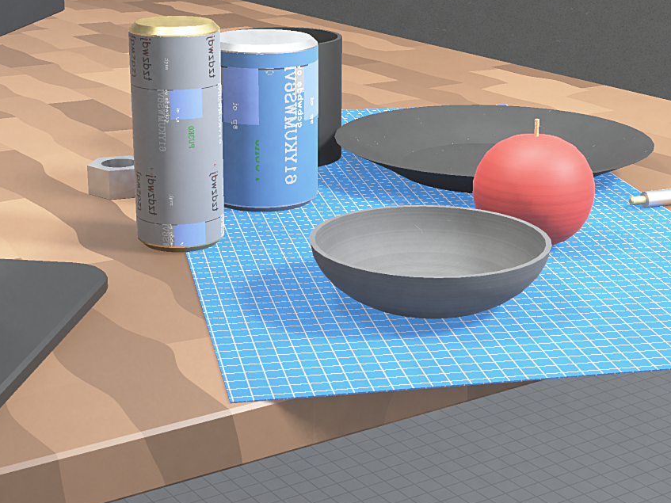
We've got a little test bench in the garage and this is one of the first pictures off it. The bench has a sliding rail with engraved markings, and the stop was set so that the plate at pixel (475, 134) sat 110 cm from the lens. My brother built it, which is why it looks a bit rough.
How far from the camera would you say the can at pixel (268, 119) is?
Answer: approximately 88.9 cm
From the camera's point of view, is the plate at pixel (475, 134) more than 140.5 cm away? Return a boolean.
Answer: false
